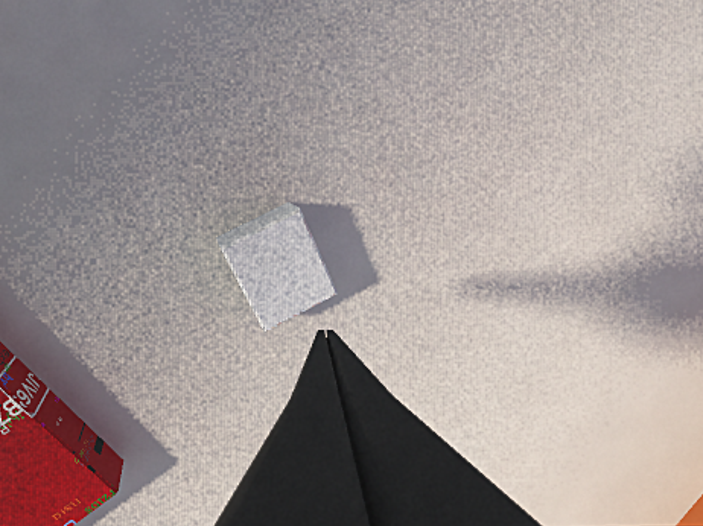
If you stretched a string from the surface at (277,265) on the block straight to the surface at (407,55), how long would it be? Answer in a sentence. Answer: A straight line from the surface at (277,265) on the block to the surface at (407,55) would be 124mm long.
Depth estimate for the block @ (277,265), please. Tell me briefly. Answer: The depth of the block @ (277,265) is 201mm.
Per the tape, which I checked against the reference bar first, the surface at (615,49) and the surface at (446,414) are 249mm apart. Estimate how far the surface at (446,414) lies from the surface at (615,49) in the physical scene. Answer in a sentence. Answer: From the surface at (615,49) to the surface at (446,414) it is 249mm.
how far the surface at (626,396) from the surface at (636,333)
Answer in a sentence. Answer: The segment joining the surface at (626,396) and the surface at (636,333) has a length of 51mm.
